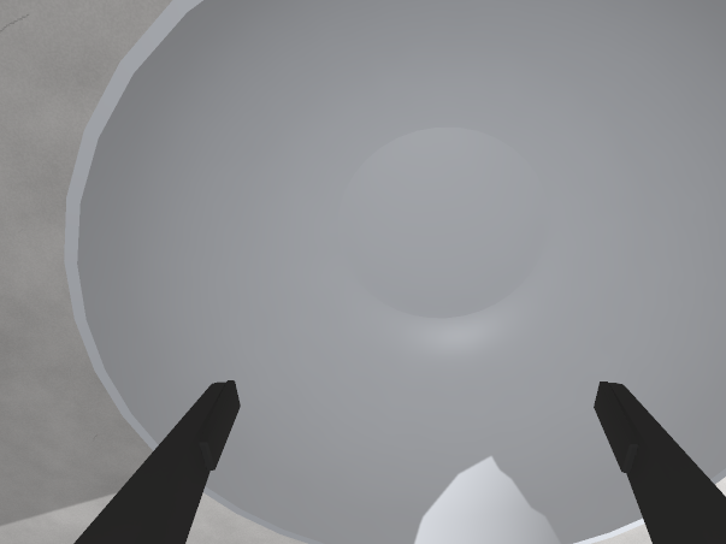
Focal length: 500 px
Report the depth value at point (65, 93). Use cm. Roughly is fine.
approximately 18 cm
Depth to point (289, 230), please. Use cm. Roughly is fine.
approximately 19 cm
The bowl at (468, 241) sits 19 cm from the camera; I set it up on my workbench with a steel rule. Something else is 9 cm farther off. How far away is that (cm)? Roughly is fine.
28 cm
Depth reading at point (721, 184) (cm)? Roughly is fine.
approximately 14 cm
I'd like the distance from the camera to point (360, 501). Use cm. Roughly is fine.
approximately 19 cm
